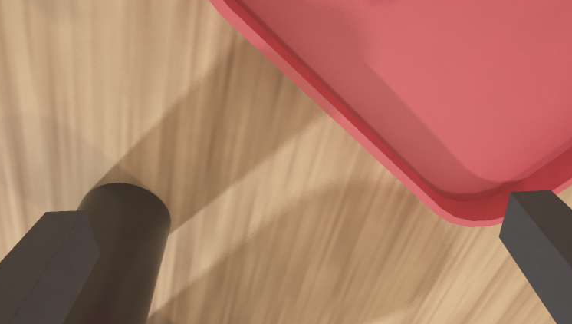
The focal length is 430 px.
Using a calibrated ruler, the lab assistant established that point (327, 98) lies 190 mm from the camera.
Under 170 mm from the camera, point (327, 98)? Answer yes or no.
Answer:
No.
